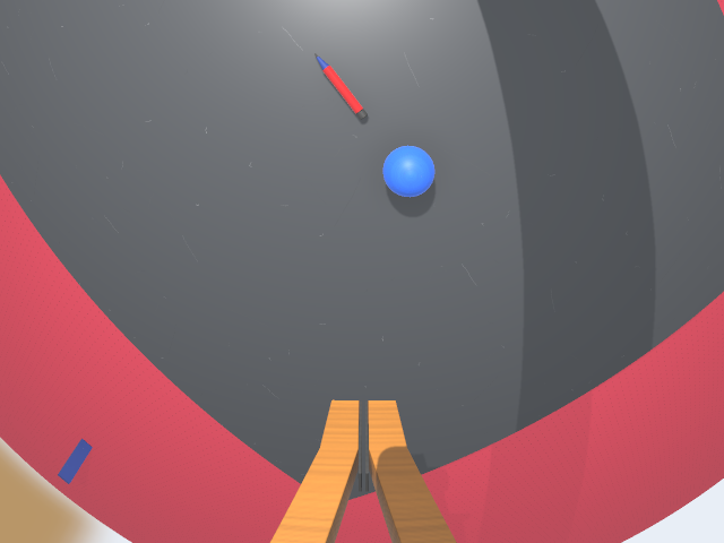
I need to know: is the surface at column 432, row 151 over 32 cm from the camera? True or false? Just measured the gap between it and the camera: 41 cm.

True.

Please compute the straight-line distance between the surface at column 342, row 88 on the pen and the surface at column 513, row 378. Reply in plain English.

I get 48.7 cm.

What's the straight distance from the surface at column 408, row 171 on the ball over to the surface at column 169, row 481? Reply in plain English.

I get 263.1 cm.

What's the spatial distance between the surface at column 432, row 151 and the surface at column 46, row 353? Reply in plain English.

It comes to 234 cm.

